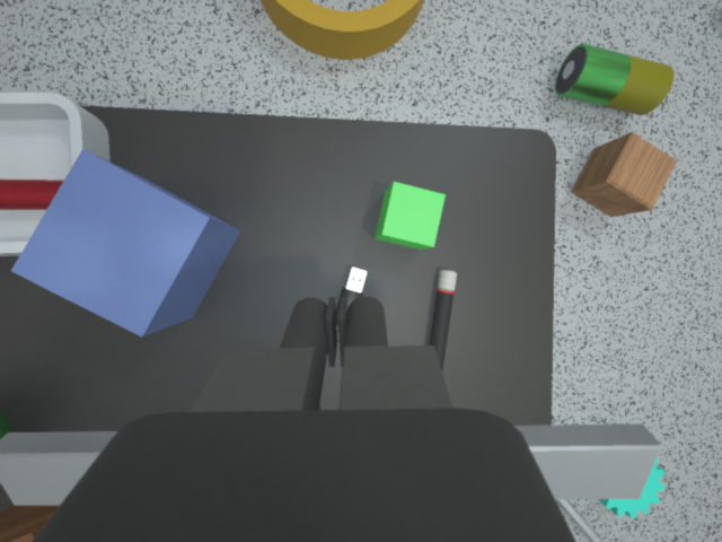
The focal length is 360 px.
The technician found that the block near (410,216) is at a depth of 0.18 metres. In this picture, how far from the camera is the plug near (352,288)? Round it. 0.2 metres
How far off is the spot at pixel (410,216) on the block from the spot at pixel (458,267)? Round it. 0.05 metres
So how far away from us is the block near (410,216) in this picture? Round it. 0.18 metres
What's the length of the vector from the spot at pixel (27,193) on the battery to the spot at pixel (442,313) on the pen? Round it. 0.21 metres
